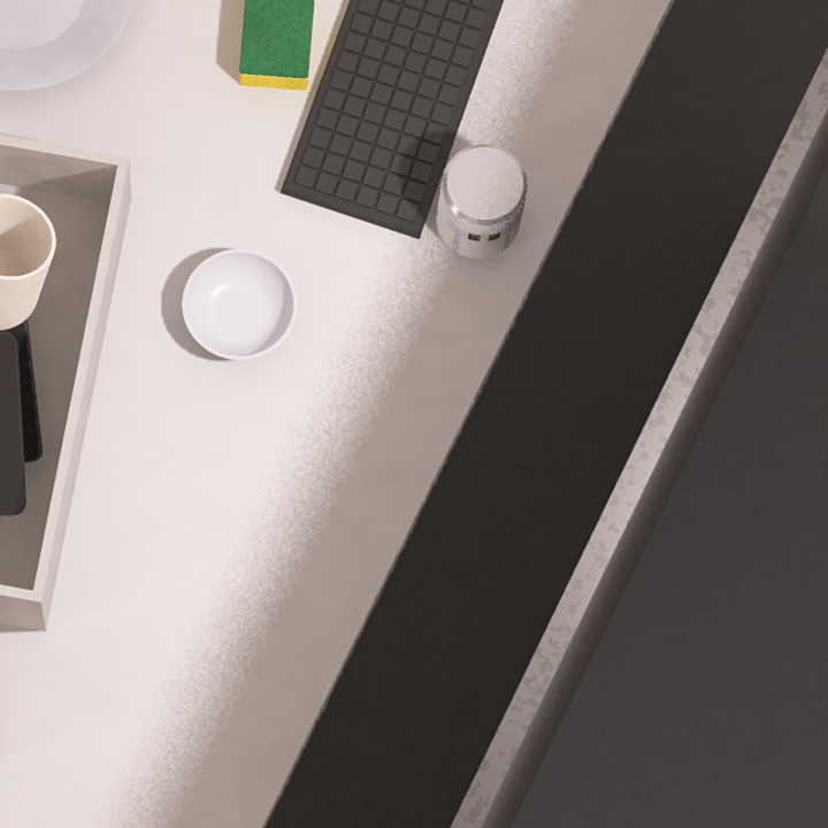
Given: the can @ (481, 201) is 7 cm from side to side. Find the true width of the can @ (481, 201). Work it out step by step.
Real size ≈ 7.0 cm, as given
So the width is 7.0 cm.
